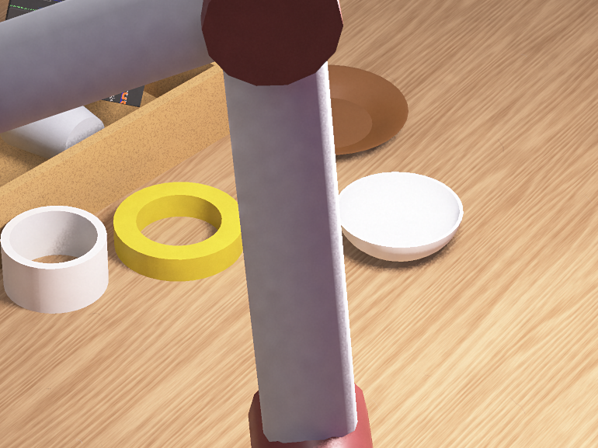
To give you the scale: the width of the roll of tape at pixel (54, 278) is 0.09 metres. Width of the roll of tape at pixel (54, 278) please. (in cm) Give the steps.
Actual span ≈ 9.0 cm, as given
So the width is 9.0 cm.
